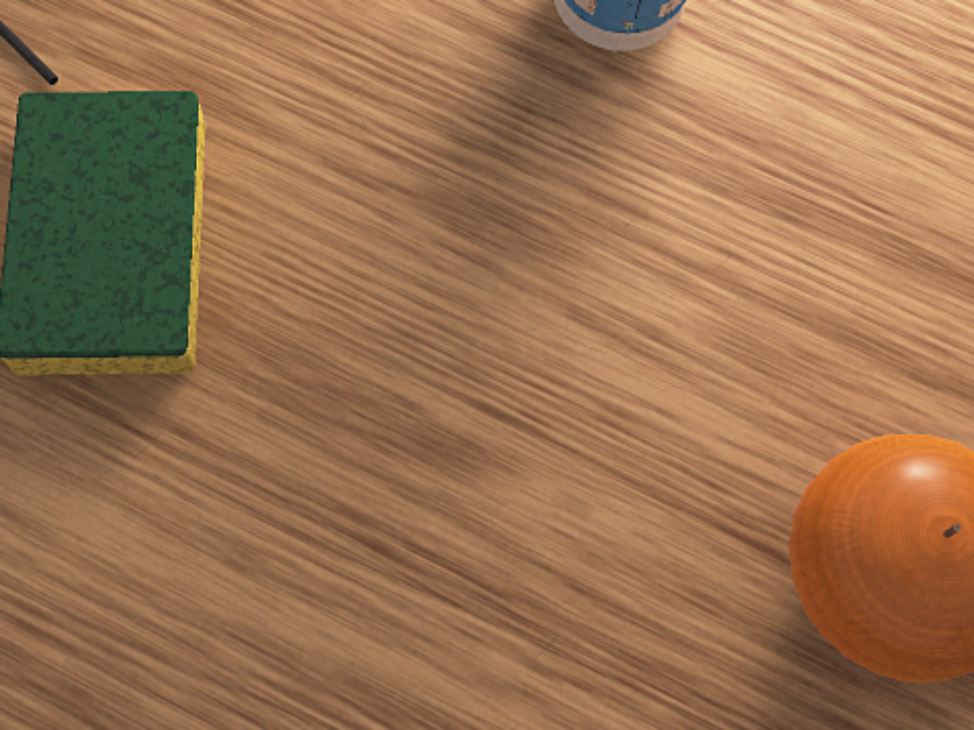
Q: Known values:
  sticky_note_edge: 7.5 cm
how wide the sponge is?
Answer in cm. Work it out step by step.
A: Depth ≈ 60.1 cm
Opposite edges: (7, 228), (199, 236)
Size in pixels = sqrt((199 - 7)^2 + (236 - 228)^2) = 192 px
Focal length ≈ 1590 px
Physical size = depth * size in pixels / focal length = 60.1 * 192 / 1590 = 7.3 cm
